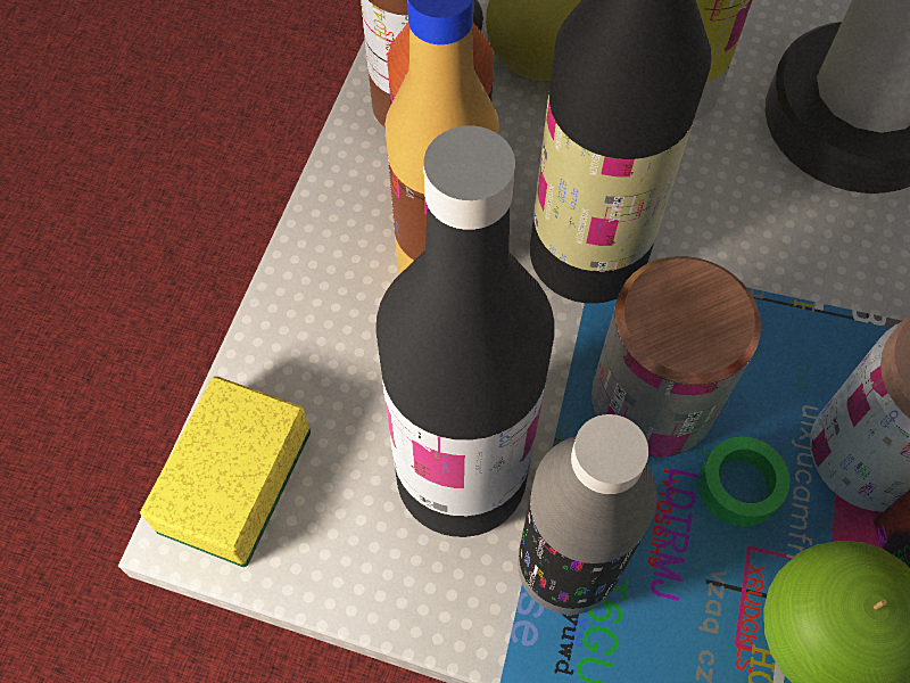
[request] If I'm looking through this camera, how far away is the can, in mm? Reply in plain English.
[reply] Approximately 525 millimeters.
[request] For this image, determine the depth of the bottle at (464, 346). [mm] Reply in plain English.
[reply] About 410 millimeters from the camera.
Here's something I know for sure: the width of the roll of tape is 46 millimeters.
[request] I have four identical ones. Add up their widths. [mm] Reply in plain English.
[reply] Going by the figure you gave, it's 184 millimeters.
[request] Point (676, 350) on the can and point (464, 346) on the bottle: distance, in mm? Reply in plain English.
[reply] 156 millimeters
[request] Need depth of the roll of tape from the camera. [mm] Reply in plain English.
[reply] 600 millimeters.
